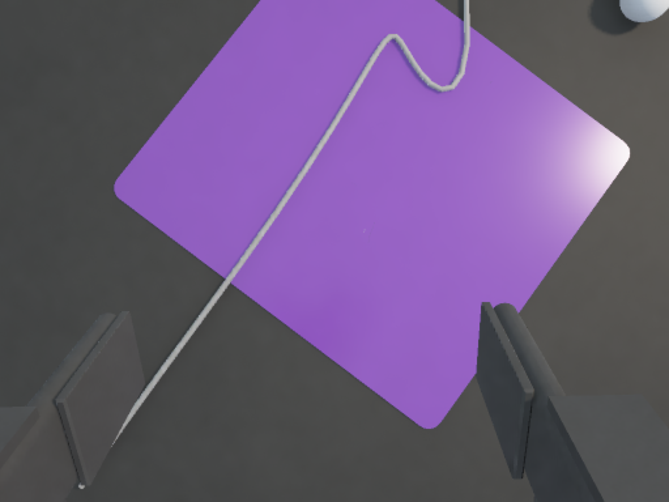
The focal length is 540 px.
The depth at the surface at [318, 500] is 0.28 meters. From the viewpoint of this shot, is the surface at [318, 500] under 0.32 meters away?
yes

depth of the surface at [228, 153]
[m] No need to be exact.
approx. 0.29 meters

